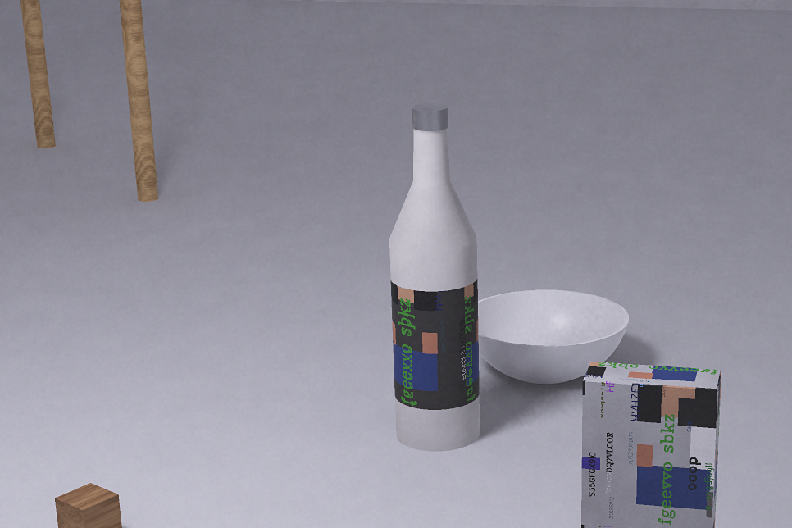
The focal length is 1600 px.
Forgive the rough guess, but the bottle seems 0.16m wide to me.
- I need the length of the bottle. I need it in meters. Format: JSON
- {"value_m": 0.306}
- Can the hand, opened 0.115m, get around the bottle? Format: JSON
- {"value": true}
